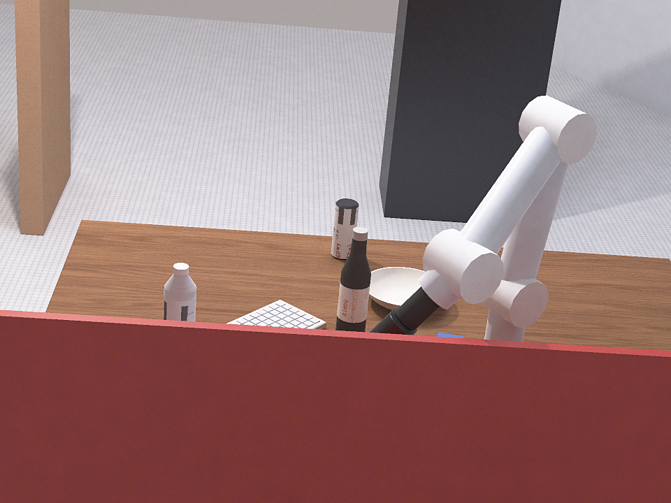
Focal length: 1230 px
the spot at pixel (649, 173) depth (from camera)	17.3 ft.
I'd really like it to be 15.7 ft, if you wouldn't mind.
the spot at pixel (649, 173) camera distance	17.3 ft.
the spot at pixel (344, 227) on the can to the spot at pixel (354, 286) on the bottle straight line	1.2 ft.
